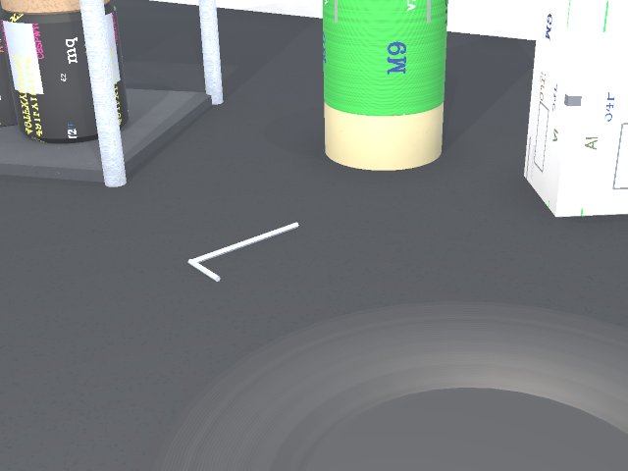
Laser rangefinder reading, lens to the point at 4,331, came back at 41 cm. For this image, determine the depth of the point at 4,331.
41 cm.
